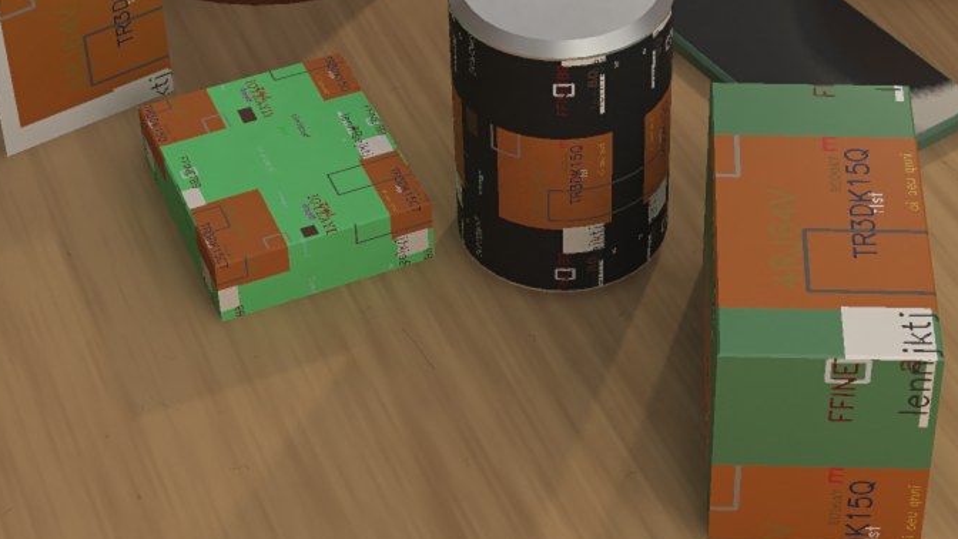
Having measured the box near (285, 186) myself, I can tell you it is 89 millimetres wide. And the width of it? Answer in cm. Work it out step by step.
Actual size = 8.9 cm (as stated)
There's nothing to calculate: the width is 8.9 cm.
